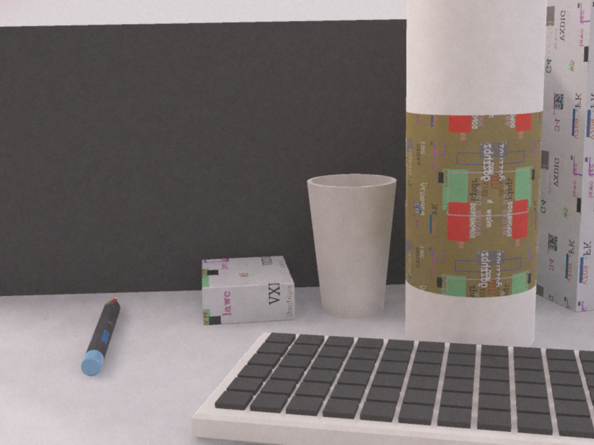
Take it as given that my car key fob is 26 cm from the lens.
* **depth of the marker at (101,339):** 53.6 cm
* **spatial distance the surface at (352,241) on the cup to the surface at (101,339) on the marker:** 18.7 cm
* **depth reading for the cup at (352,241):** 58.4 cm
